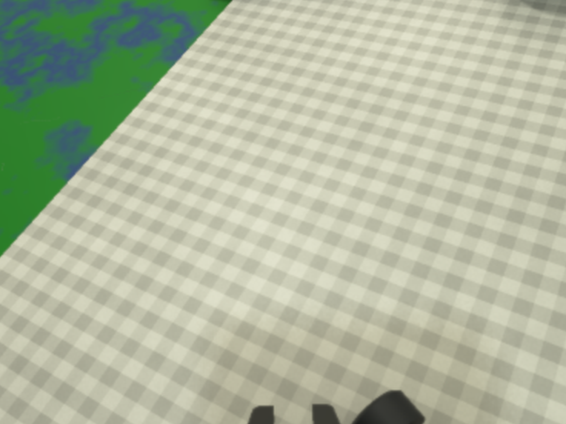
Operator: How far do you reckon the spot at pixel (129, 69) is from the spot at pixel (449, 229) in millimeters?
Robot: Around 169 mm, point to point.
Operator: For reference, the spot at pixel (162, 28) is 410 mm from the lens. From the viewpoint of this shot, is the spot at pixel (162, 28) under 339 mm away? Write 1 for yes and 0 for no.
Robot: 0
